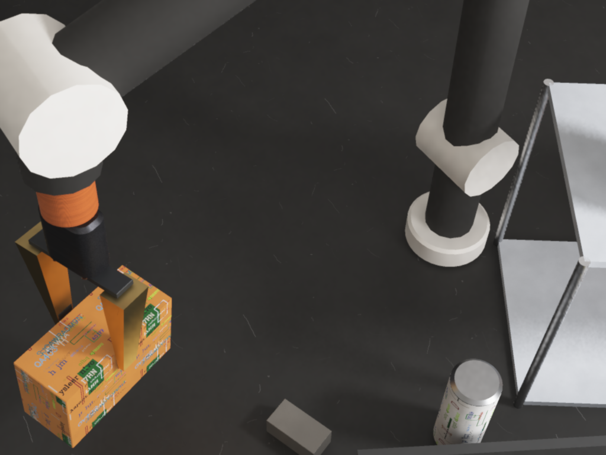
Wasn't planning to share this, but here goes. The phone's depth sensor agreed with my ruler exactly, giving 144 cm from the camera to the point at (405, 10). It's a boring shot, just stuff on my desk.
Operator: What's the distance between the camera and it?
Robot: 144 cm
